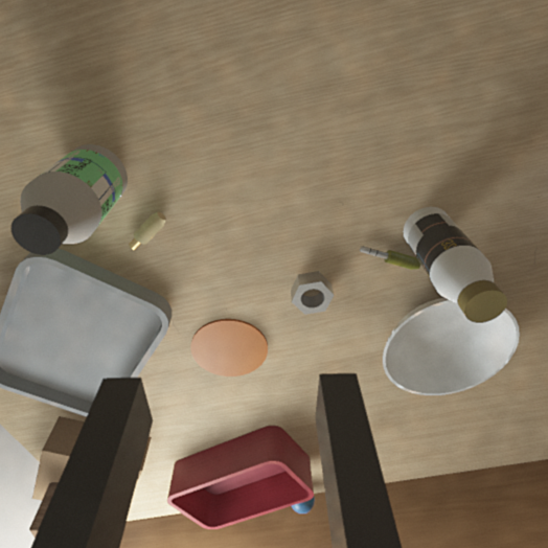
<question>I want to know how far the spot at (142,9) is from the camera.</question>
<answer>Roughly 286 millimetres</answer>
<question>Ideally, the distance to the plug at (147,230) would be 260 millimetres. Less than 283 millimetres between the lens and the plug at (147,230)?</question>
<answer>Nope</answer>
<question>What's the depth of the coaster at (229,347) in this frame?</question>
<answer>Roughly 465 millimetres</answer>
